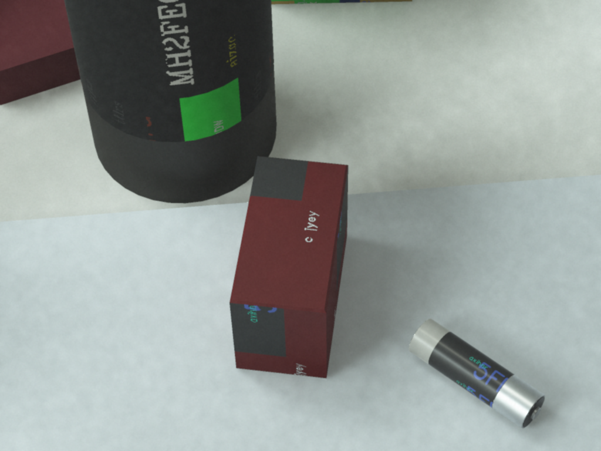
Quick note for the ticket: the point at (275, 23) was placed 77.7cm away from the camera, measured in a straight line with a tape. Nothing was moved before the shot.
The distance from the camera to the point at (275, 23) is 77.7cm.
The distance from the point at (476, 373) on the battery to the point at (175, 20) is 18.9cm.
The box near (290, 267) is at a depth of 61cm.
